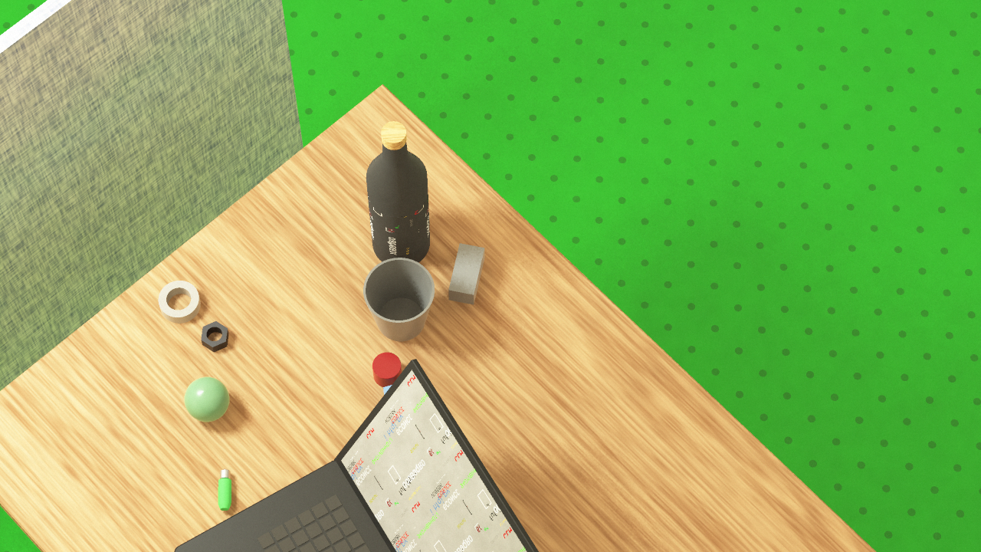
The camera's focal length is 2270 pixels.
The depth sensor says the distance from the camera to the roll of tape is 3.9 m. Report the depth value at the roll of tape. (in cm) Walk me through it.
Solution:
Distance from the camera = 390.0 cm (from the question)
Answer: 390.0 cm
